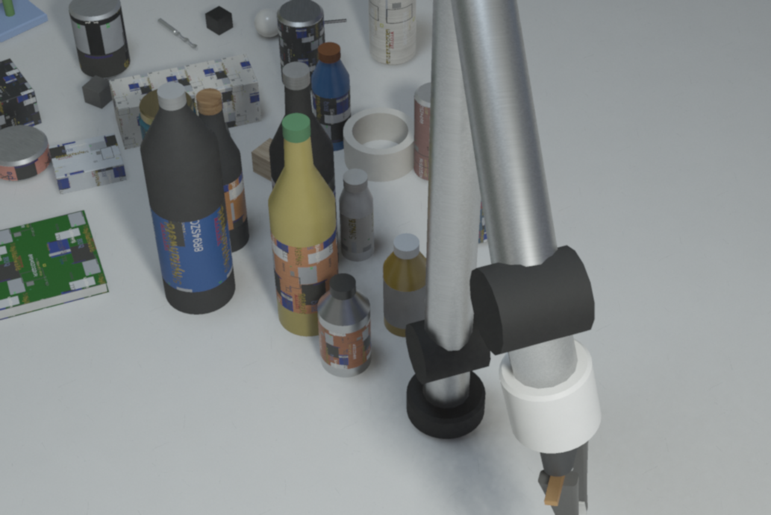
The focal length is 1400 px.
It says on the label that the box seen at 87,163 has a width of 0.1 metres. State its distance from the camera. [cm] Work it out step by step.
Physical size = 10.0 cm (as stated)
Edge pixels: (54, 170), (120, 156)
Size in pixels = √((120 - 54)² + (170 - 156)²) = 67 px
Distance = focal length · physical size / size in pixels = 1400 · 10.0 / 67 = 209.0 cm
